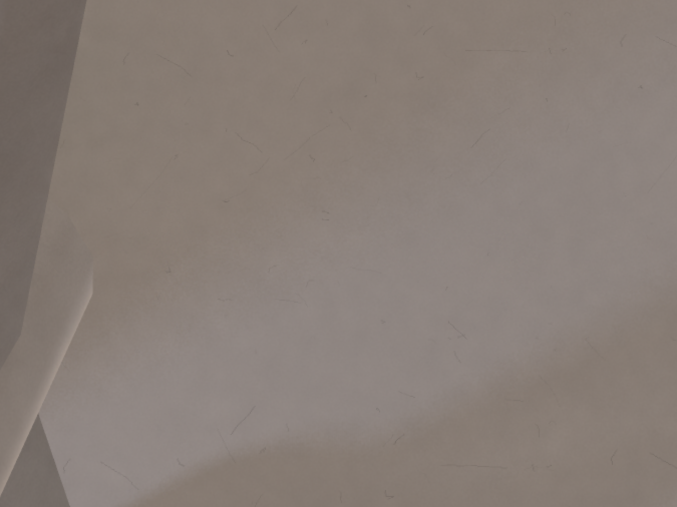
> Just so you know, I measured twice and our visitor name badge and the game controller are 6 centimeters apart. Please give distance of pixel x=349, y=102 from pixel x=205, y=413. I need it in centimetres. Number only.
12.2
